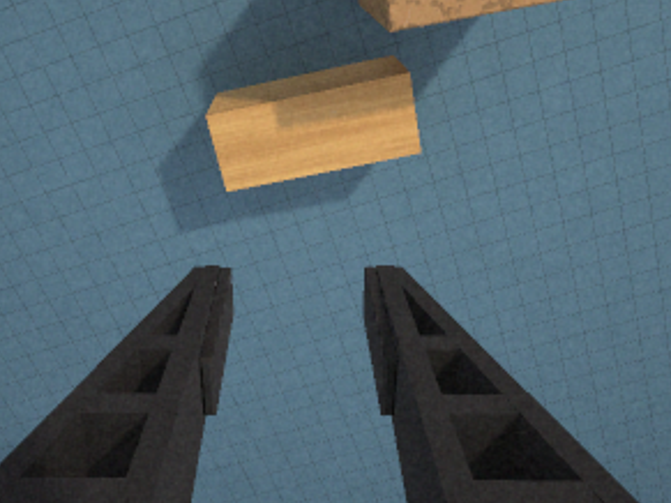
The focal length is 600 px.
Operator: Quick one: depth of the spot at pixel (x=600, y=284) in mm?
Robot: 364 millimeters
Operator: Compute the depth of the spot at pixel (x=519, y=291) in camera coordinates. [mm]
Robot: 362 millimeters
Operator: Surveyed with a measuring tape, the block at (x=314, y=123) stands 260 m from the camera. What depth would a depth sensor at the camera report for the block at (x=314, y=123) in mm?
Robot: 260 m can't be right. It looks like about 261 millimeters.
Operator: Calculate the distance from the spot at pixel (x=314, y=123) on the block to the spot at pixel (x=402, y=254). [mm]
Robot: 112 millimeters
